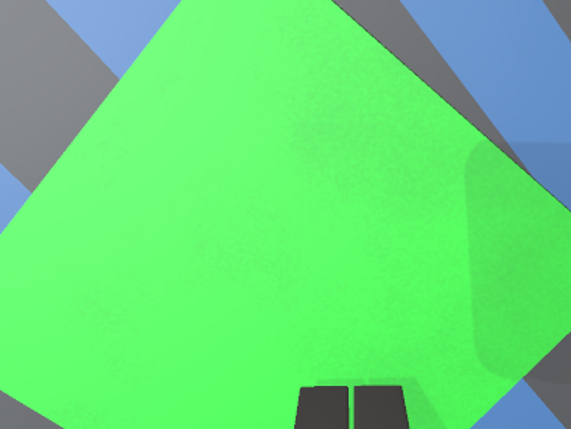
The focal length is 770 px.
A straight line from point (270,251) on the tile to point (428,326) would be 34 mm long.
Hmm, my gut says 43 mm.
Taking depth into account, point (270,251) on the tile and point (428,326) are 34 mm apart.
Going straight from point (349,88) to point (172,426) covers 75 mm.
